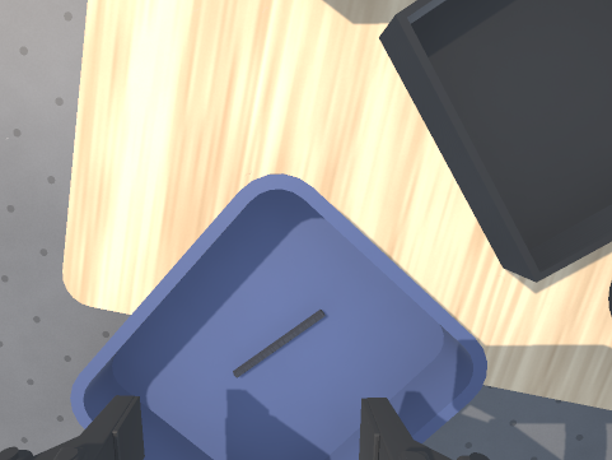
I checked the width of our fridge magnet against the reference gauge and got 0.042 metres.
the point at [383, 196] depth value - 0.161 metres
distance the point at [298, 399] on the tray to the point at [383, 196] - 0.099 metres
